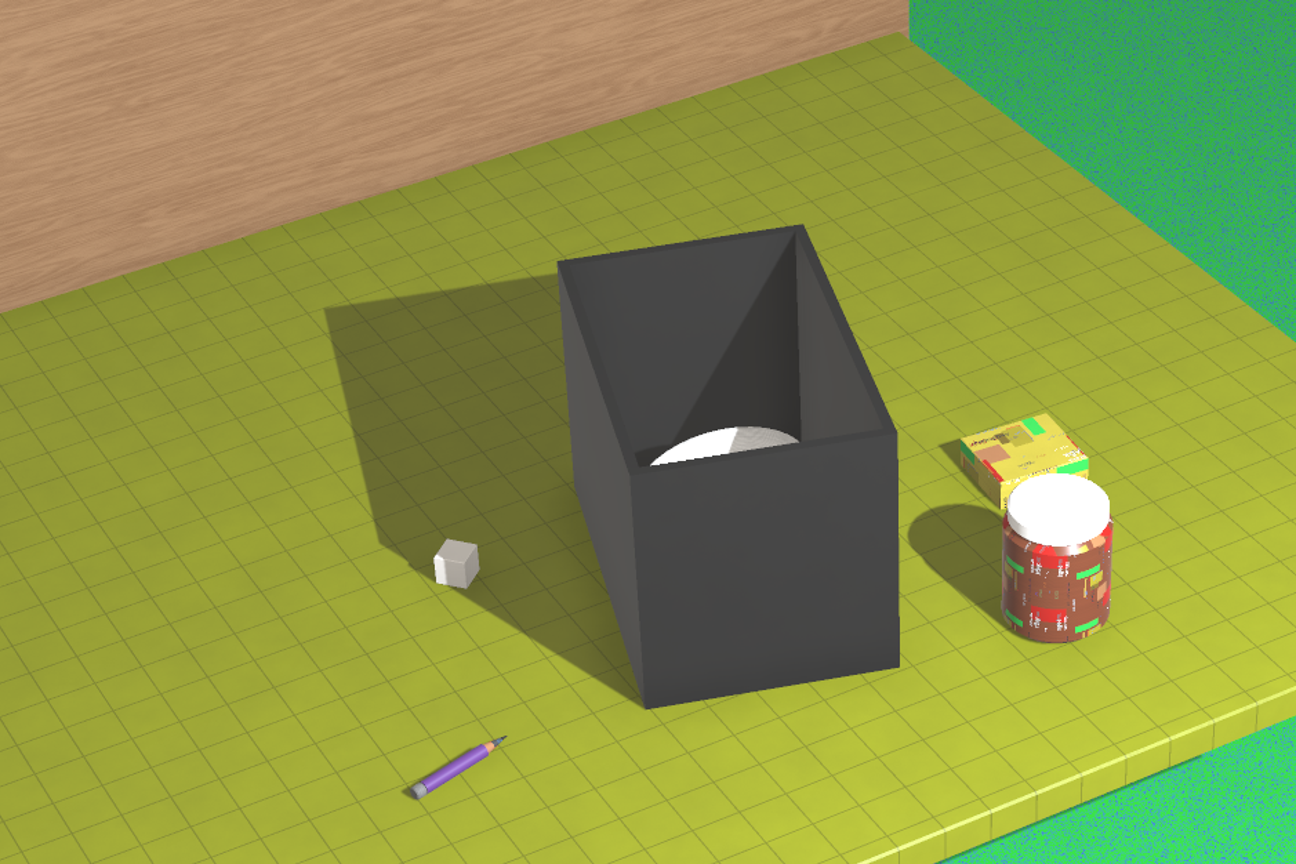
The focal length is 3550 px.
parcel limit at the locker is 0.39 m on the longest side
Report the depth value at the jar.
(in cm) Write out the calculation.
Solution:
True size ≈ 8.3 cm
Edge pixels: (1002, 558), (1111, 558)
Apparent size = 1111 - 1002 = 109 px
Distance = focal length × true size / apparent size = 3550 × 8.3 / 109 = 270.3 cm
